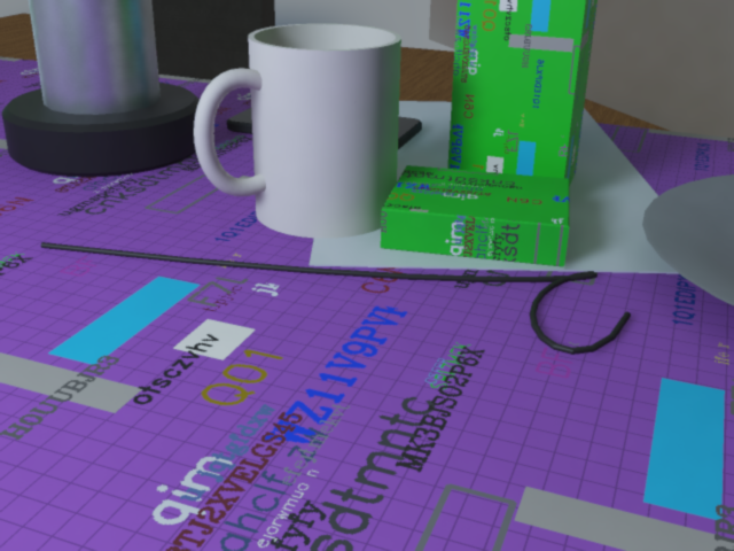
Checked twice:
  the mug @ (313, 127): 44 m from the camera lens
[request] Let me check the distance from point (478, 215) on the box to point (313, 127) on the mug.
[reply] Just about 9.6 centimetres.
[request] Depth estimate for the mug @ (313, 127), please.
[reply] It looks closer to 43.7 centimetres, so I'd double-check that 44 m.
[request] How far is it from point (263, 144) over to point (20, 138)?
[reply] It comes to 19.3 centimetres.
